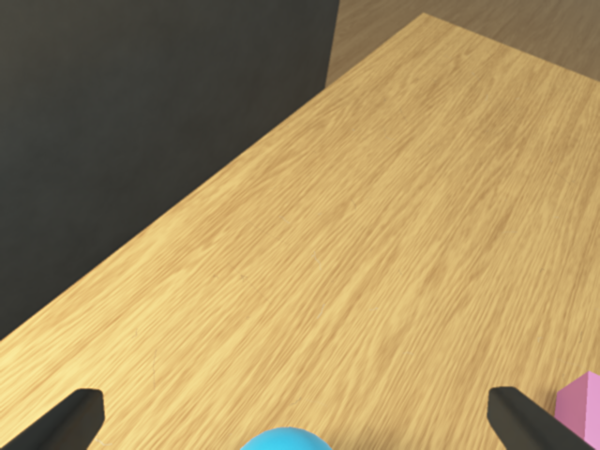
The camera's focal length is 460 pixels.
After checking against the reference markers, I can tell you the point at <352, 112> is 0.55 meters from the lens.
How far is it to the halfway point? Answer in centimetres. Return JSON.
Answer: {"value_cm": 27.5}
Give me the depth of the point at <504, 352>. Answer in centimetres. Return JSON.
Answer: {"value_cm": 36.5}
